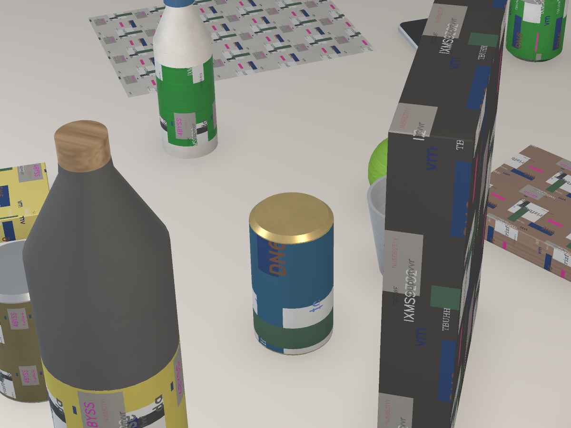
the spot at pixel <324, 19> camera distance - 1.462m
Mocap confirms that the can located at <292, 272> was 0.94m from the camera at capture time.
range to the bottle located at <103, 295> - 0.697m
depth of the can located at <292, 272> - 0.94m
